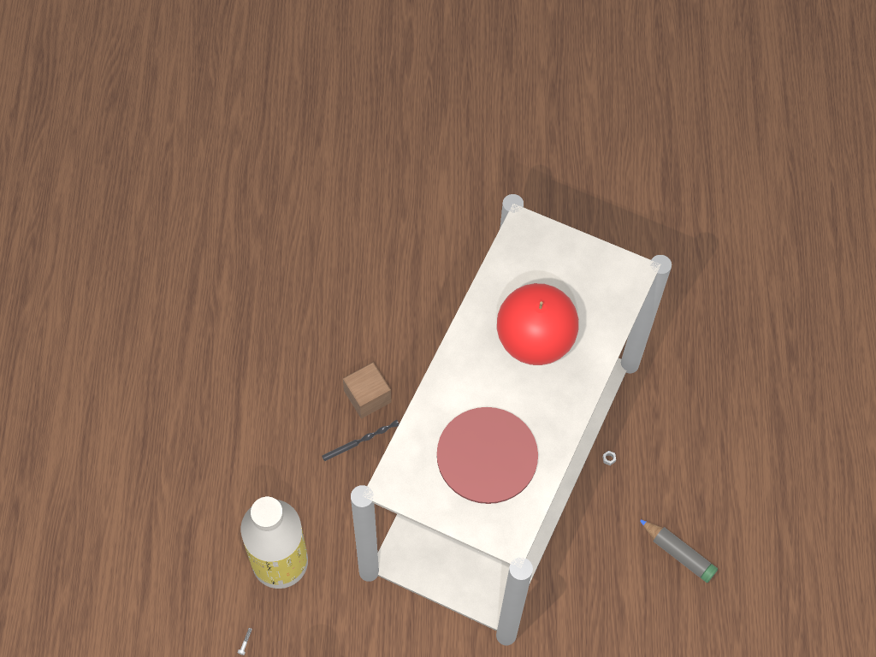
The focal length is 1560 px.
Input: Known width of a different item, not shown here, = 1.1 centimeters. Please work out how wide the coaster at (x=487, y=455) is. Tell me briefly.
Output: About 9 centimeters across.
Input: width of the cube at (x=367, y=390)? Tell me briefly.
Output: I'd estimate 4 centimeters.
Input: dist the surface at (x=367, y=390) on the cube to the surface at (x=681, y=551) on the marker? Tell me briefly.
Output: My estimate is 37 centimeters.
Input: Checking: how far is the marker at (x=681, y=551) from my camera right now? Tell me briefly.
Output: That's 161 centimeters.
